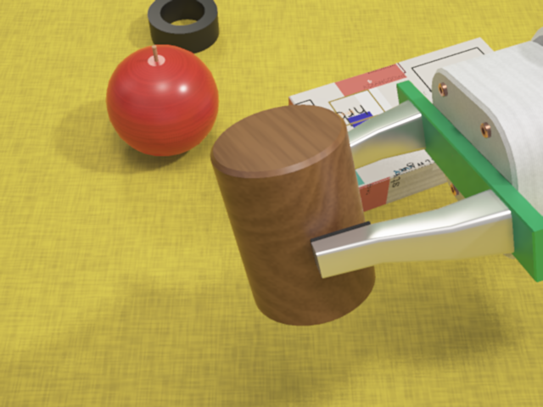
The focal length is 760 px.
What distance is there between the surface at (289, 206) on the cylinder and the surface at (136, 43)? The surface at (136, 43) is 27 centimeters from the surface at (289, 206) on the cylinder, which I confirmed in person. 27 centimeters
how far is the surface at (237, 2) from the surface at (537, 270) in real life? 31.4 centimeters
